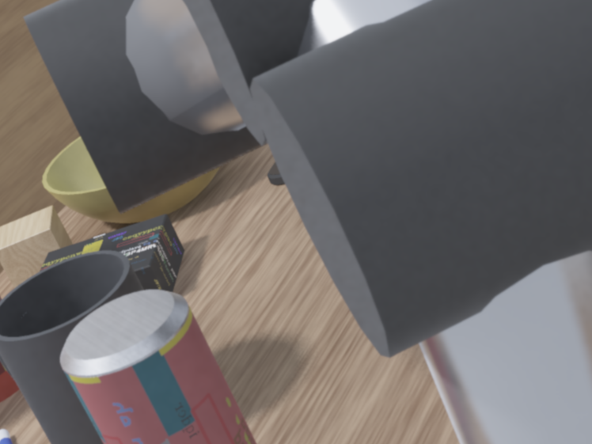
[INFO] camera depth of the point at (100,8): 0.594 m
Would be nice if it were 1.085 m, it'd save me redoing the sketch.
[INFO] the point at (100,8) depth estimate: 0.594 m
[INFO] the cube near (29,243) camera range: 0.929 m
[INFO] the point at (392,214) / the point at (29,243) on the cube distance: 0.573 m
